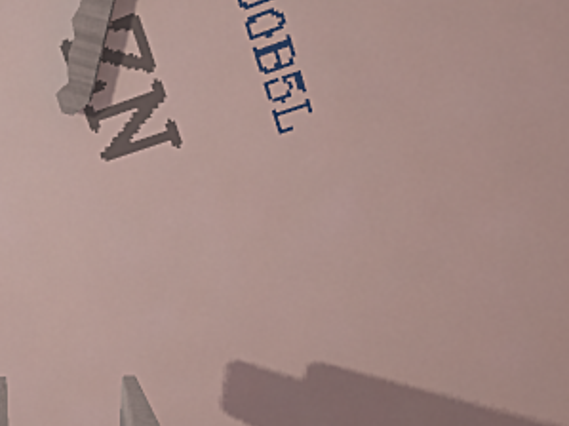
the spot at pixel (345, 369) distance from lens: 0.134 m
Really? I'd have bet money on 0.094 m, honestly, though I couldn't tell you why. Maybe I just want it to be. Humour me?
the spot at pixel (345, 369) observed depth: 0.134 m
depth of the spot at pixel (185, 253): 0.124 m
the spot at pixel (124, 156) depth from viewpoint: 0.117 m
